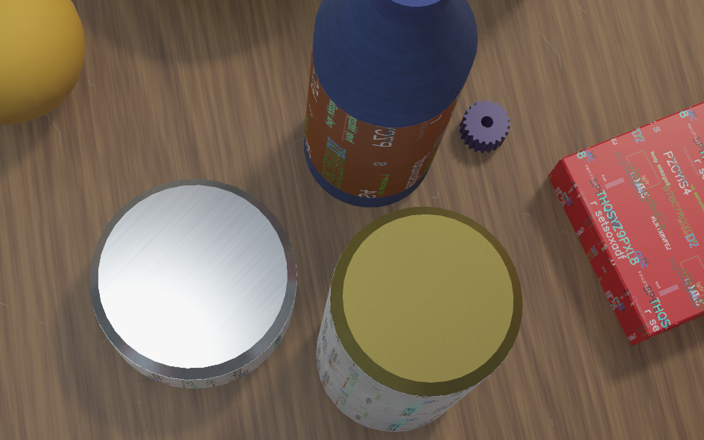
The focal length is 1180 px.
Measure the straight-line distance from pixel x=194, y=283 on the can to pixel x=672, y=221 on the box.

20.8 cm

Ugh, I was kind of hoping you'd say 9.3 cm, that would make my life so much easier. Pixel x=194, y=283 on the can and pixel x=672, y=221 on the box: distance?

20.8 cm

